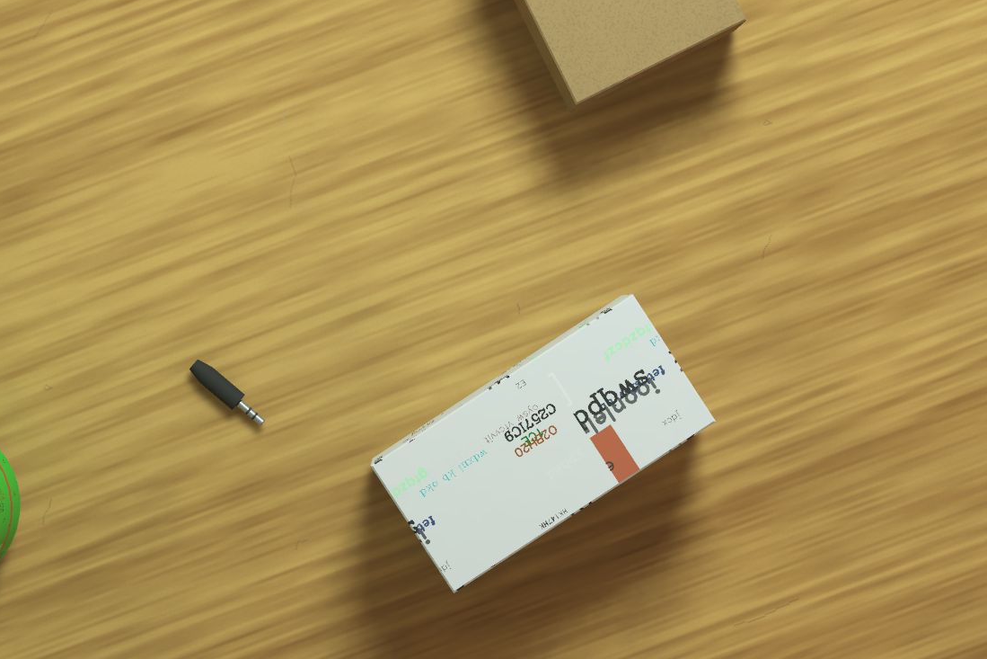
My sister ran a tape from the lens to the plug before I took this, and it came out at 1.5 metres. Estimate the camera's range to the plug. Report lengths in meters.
I'll go with the given 1.5 metres.
